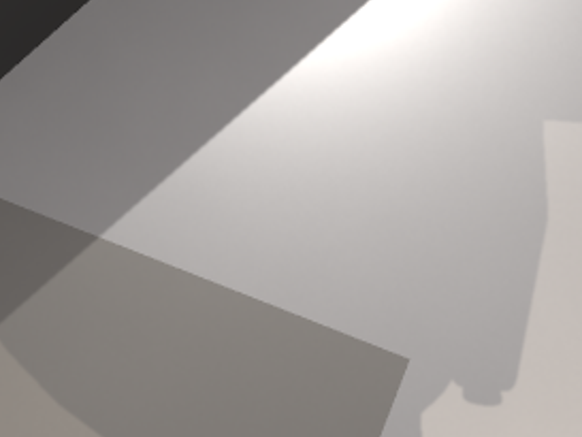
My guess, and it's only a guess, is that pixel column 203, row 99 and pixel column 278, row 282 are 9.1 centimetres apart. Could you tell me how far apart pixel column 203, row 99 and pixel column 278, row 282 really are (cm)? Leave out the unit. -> 2.6
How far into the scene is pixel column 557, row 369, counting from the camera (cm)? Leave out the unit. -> 13
